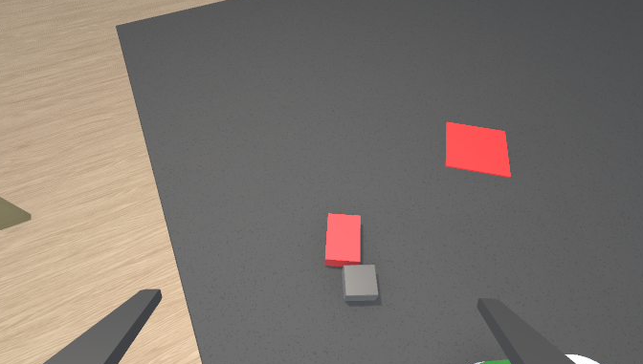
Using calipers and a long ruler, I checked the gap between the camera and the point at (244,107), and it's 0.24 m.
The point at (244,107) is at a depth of 0.24 m.
